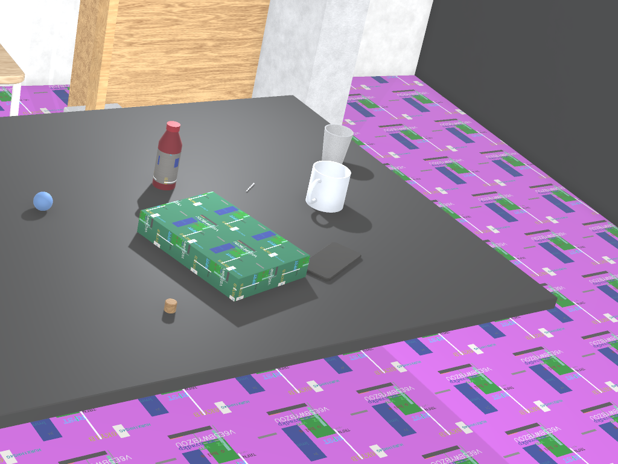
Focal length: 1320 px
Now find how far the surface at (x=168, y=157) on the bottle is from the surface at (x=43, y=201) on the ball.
about 0.31 metres
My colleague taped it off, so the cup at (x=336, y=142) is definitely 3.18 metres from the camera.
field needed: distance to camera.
3.18 metres
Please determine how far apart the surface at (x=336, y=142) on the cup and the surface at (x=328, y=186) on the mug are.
about 0.24 metres
